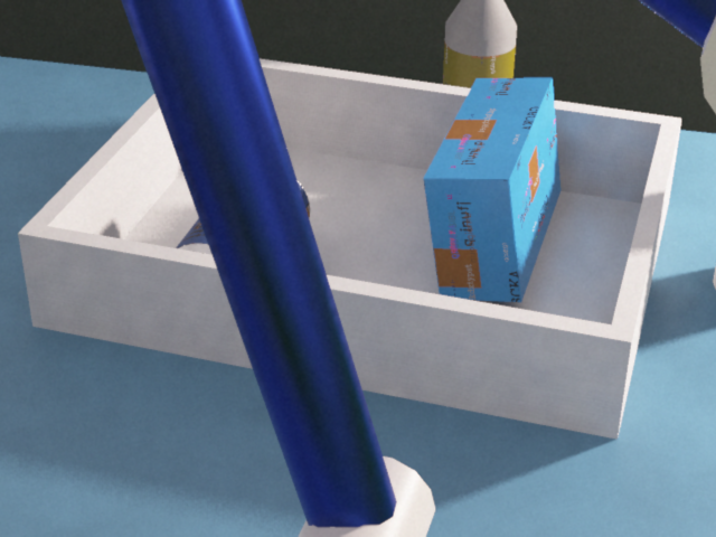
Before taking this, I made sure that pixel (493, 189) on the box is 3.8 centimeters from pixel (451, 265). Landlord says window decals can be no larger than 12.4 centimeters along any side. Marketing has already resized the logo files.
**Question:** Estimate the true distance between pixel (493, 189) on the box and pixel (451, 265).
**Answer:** Straight line: 3.8 centimeters.

